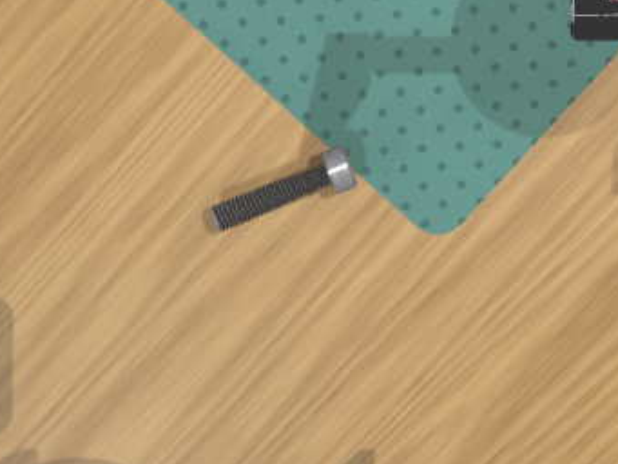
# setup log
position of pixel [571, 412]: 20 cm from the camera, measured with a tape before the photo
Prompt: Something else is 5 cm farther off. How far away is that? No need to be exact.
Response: 25 cm

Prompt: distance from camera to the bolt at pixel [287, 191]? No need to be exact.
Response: 18 cm

